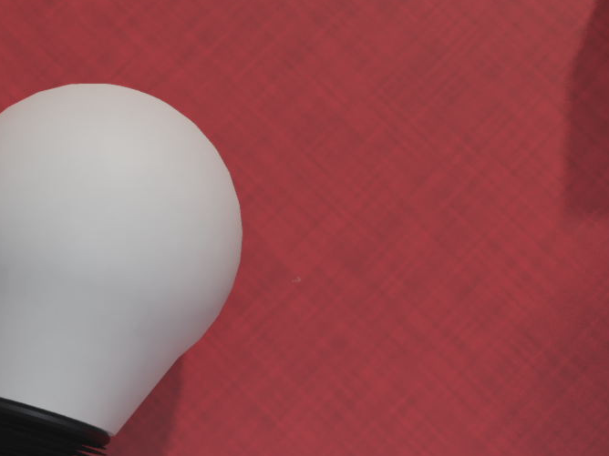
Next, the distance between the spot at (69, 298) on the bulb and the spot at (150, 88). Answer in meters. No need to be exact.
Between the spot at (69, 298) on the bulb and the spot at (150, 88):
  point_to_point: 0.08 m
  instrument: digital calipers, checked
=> 0.08 m.
